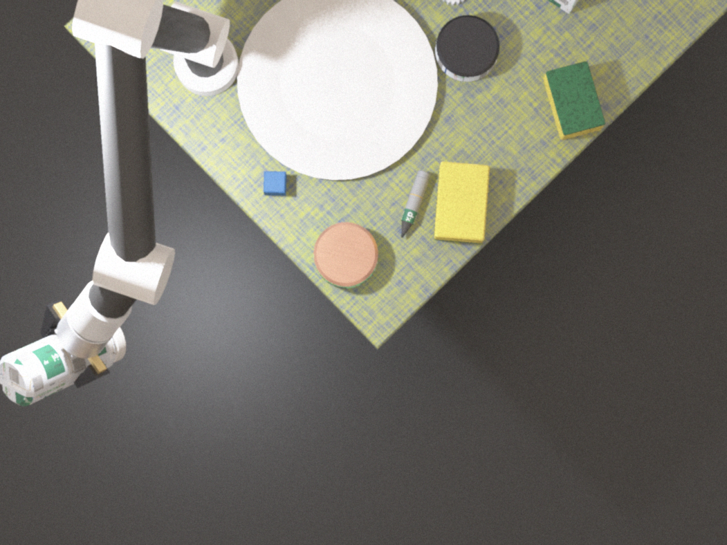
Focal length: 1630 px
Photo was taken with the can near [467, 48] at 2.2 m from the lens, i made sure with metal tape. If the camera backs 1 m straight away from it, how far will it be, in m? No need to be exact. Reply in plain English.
It works out to 3.2 m.
